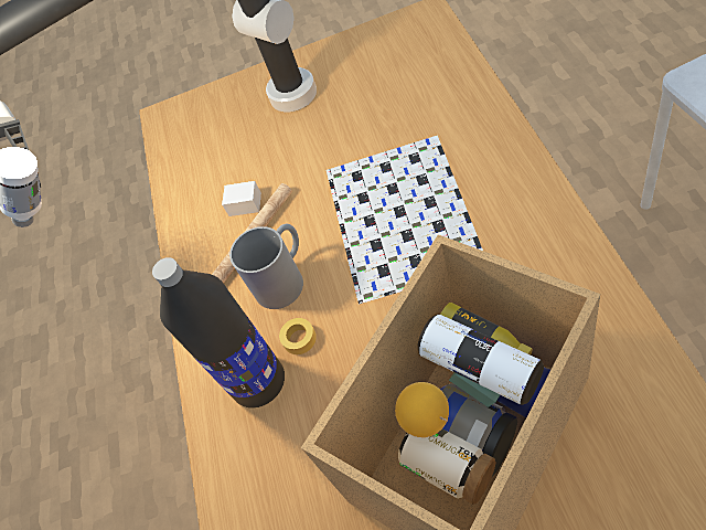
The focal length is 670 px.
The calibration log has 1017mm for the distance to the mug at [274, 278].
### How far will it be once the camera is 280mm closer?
737mm

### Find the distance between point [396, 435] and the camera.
918mm

